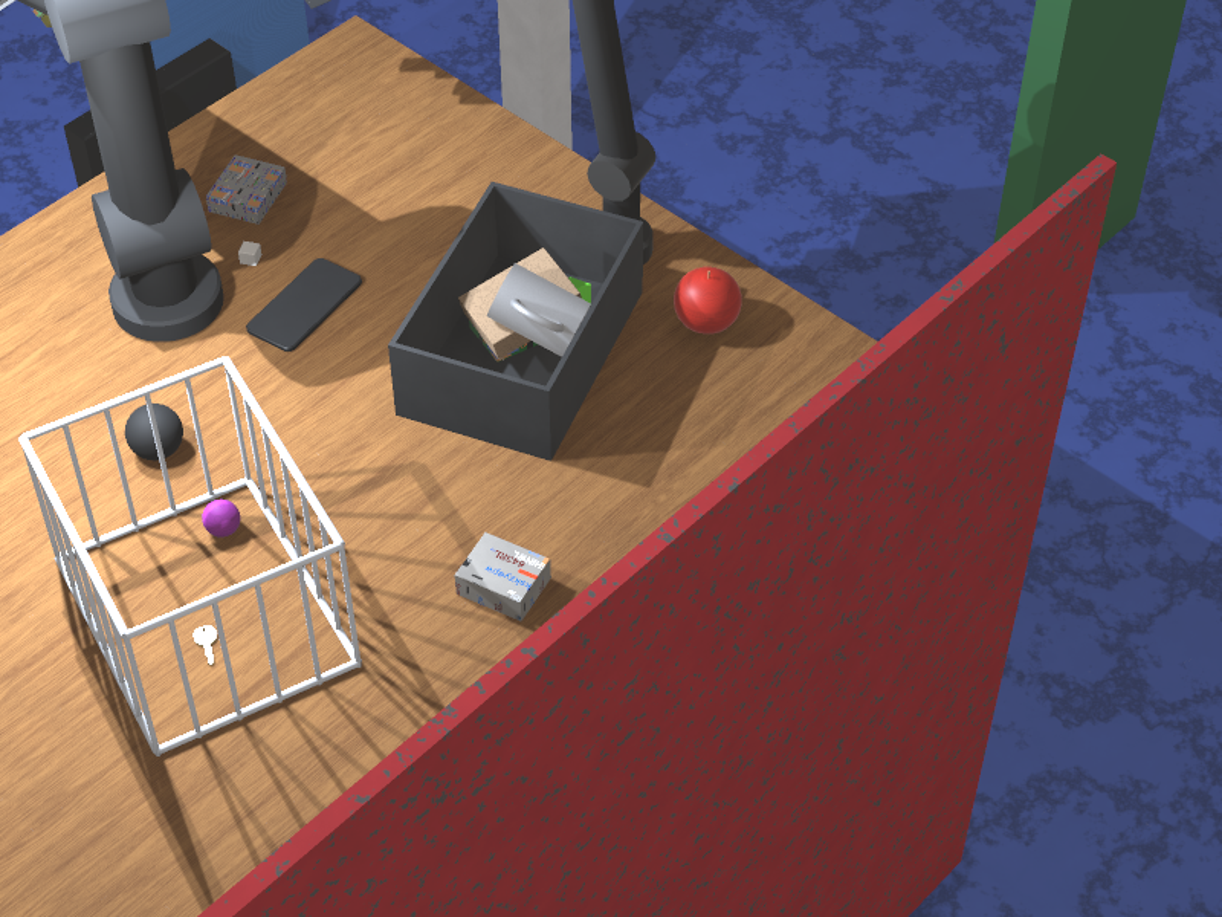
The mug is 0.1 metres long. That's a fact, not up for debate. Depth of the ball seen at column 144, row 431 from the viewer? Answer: Depth: 2.55 metres.
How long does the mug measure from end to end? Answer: 0.1 metres.
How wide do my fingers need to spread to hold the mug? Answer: 0.07 metres
